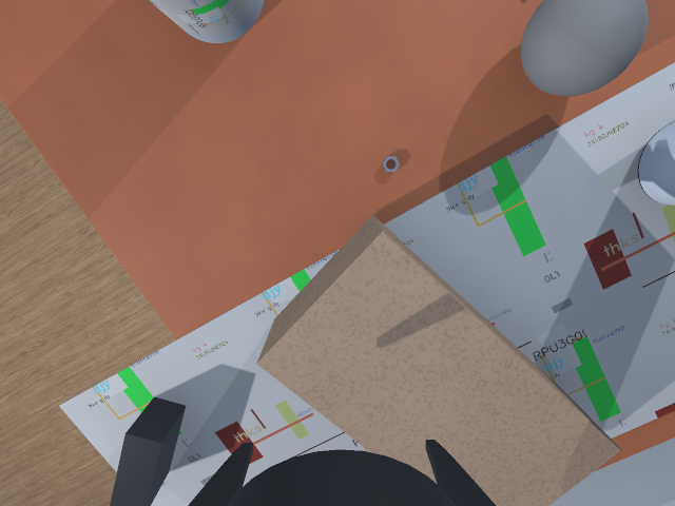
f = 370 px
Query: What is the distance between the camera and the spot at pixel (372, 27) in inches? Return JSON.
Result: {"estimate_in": 8.7}
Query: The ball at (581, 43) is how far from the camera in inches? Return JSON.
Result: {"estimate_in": 6.9}
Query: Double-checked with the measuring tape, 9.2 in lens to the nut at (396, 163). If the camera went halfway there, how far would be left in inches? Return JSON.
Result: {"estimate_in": 4.6}
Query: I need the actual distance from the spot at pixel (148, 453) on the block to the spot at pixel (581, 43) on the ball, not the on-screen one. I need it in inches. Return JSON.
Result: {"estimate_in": 13.5}
